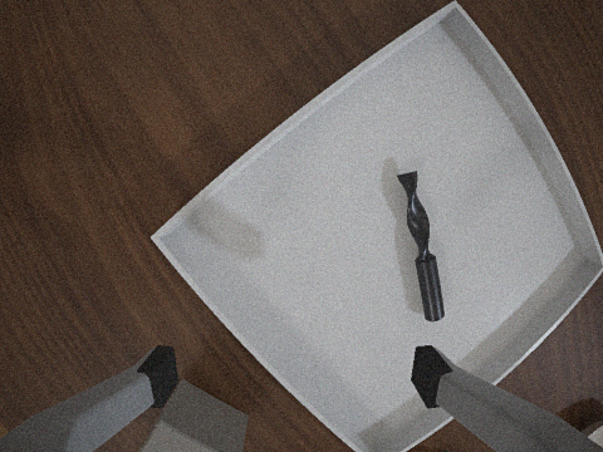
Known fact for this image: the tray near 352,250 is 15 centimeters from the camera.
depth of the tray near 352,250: 15 centimeters
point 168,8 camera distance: 14 centimeters
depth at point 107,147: 14 centimeters
